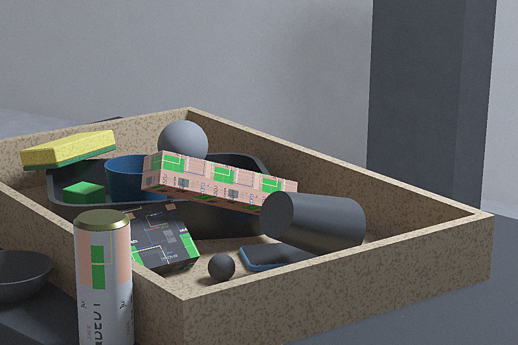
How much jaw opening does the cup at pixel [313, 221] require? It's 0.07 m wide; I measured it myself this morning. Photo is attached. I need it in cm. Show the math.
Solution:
Actual size ≈ 7.0 cm, as given
So the width is 7.0 cm.
